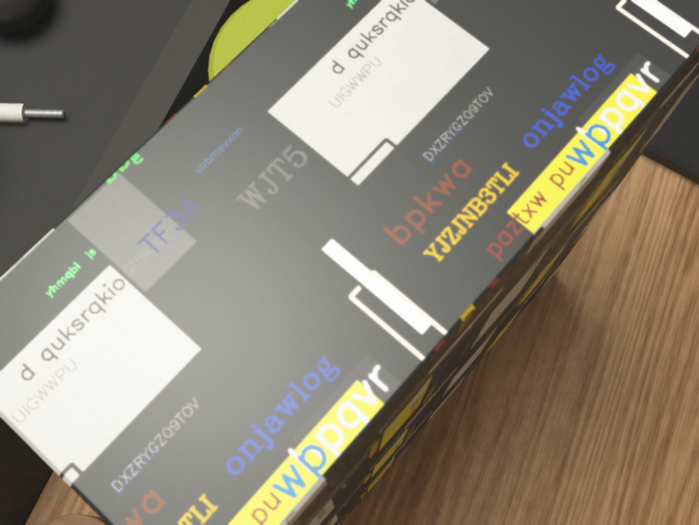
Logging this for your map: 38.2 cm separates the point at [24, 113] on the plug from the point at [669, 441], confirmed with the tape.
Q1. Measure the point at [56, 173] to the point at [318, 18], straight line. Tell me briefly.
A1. It comes to 31.8 cm.

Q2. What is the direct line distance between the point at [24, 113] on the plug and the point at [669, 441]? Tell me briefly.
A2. I'll go with the given 38.2 cm.

